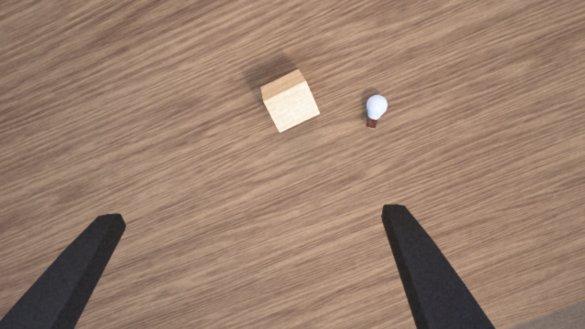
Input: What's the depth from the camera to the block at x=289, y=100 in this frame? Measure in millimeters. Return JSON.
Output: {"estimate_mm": 306}
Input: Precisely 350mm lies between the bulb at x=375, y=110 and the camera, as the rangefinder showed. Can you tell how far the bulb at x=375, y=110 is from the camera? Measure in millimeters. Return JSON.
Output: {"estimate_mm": 350}
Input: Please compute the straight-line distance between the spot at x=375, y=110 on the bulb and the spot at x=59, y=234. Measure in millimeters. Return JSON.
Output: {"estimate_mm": 406}
